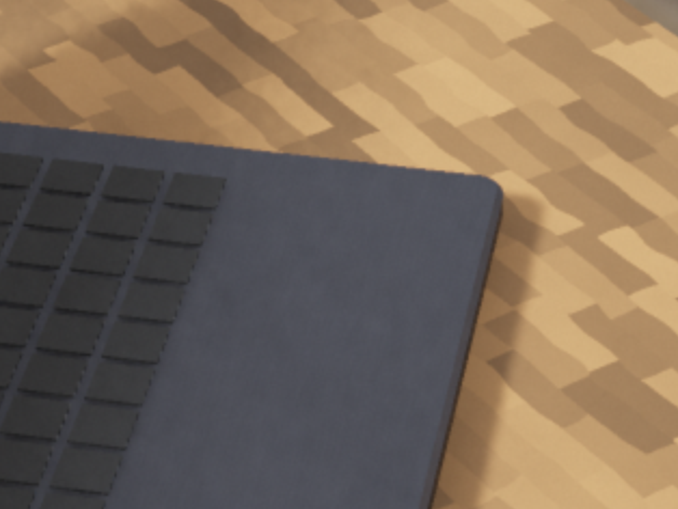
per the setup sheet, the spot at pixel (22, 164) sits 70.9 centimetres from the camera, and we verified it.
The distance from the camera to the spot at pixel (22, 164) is 70.9 centimetres.
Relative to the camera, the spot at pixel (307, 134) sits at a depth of 73.9 centimetres.
